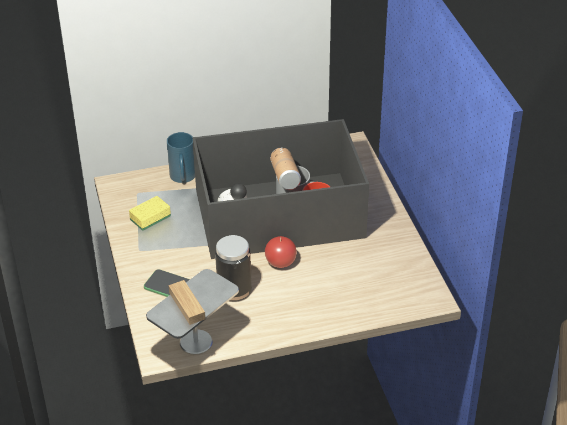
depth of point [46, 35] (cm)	526
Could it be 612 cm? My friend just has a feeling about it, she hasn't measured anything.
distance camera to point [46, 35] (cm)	526
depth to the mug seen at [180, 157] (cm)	295
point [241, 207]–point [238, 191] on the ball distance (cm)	11
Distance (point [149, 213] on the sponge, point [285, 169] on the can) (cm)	36
